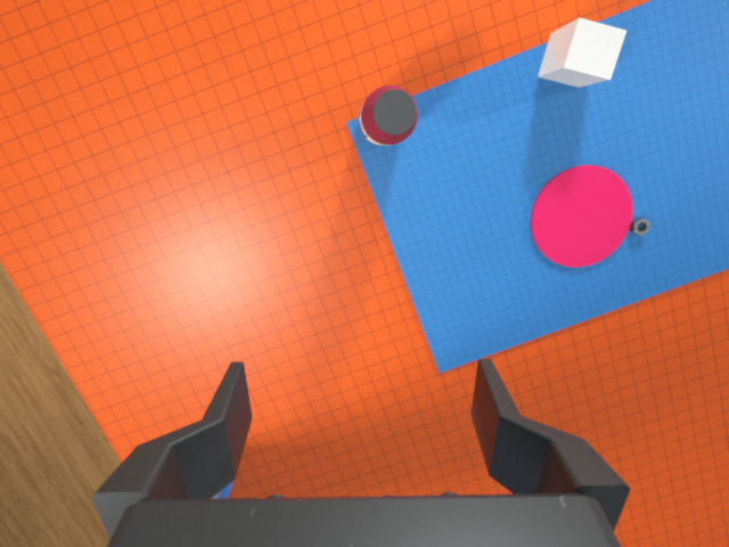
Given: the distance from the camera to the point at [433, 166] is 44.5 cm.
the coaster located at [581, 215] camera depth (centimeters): 46.1
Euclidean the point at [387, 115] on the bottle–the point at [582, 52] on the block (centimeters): 18.6
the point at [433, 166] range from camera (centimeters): 44.5
